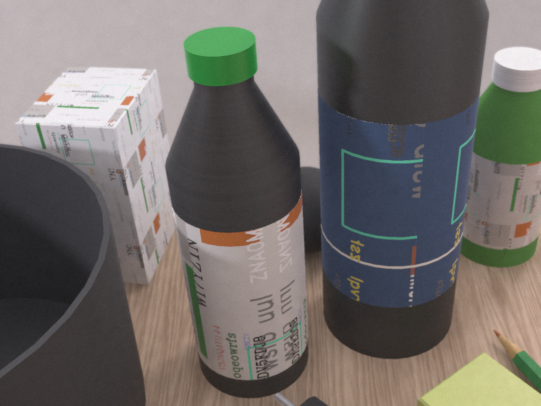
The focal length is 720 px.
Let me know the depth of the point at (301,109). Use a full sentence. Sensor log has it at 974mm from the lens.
Relative to the camera, the point at (301,109) sits at a depth of 974mm.
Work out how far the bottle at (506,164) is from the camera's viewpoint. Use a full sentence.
The bottle at (506,164) is at a depth of 559mm.
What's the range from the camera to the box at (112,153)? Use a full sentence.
The depth at the box at (112,153) is 549mm.
